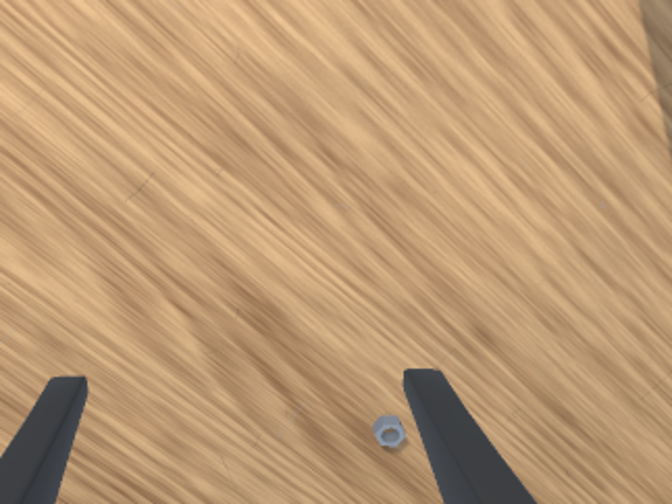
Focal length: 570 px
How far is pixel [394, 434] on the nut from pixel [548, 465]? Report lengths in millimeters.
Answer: 59 mm
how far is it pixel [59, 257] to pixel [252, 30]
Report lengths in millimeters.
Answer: 93 mm
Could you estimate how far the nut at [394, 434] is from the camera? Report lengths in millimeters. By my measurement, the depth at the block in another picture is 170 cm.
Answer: 214 mm
